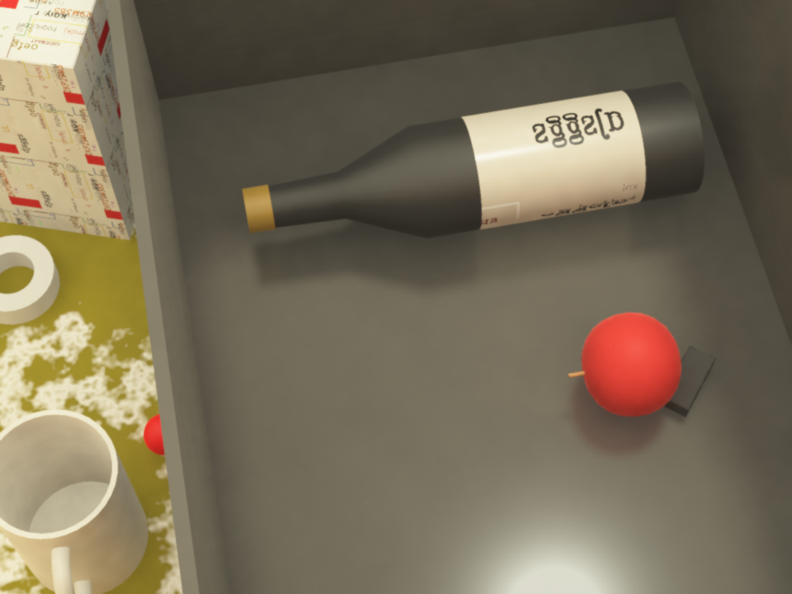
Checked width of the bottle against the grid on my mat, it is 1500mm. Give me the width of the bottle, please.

Roughly 75mm. The 1500mm figure must have the wrong number or unit.

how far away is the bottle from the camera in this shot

around 952mm

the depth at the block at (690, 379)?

around 944mm

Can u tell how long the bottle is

around 302mm

